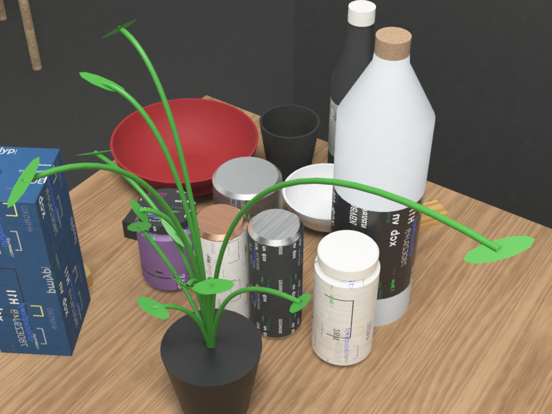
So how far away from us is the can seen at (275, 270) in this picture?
~78.4 cm
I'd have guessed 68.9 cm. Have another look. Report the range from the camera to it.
~78.4 cm
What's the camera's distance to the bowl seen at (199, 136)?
~110.1 cm
